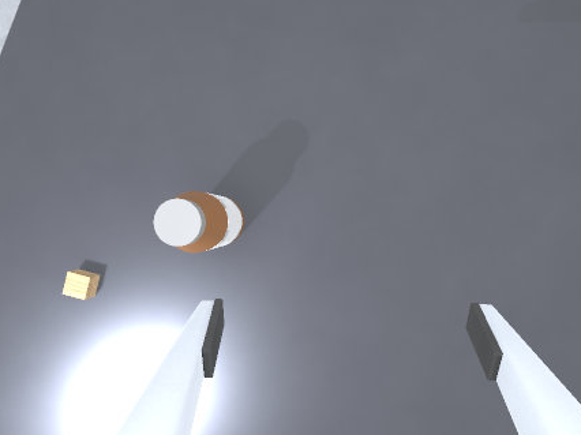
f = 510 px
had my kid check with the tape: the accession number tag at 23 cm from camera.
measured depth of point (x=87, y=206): 47 cm
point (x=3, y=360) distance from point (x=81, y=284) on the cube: 11 cm
